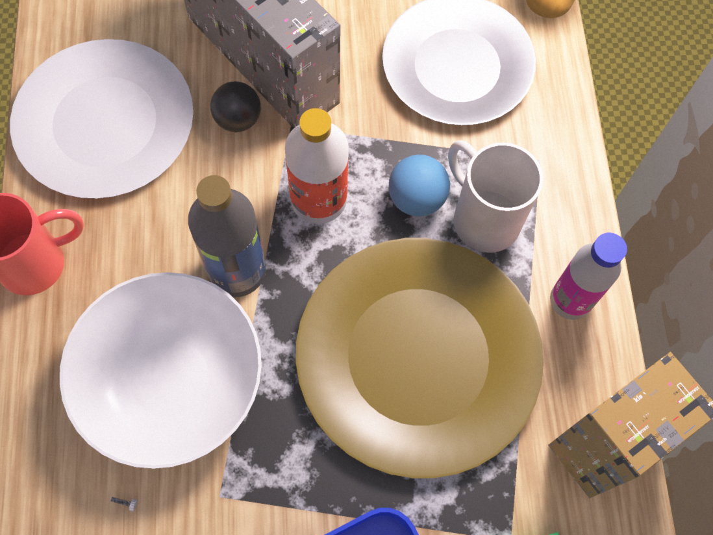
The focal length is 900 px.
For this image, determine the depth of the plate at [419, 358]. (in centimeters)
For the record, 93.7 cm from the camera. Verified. 93.7 centimetres
